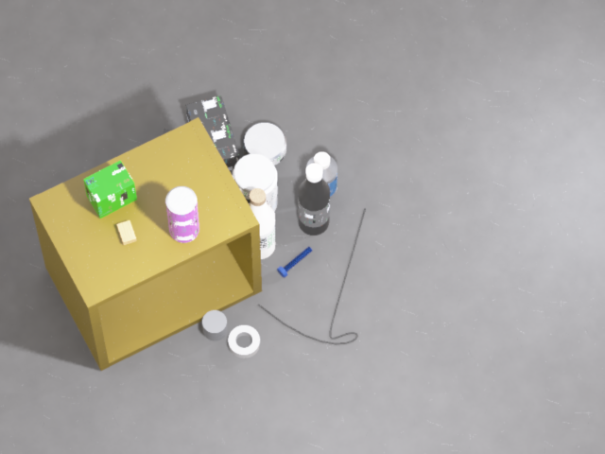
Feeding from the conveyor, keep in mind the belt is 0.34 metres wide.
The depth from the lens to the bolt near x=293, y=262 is 4.8 metres.
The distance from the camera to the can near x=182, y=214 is 4.4 metres.
